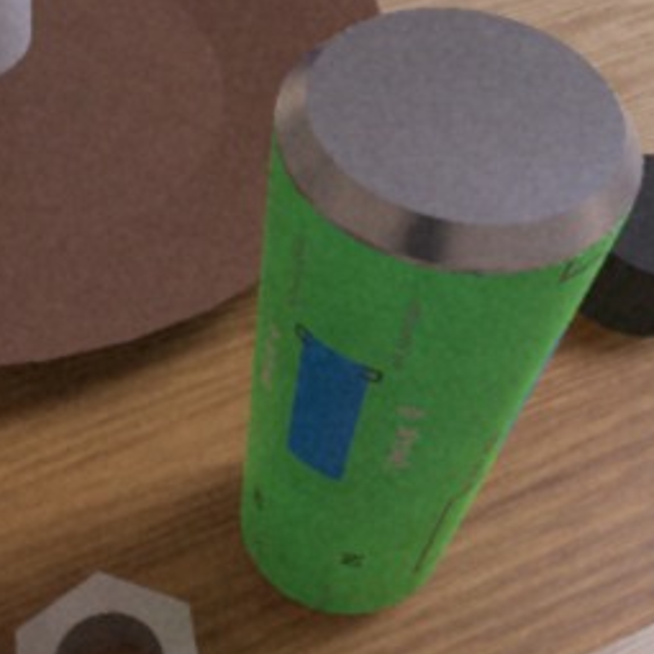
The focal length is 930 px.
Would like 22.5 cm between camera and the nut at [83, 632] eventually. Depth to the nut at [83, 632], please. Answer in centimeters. 20.3 cm
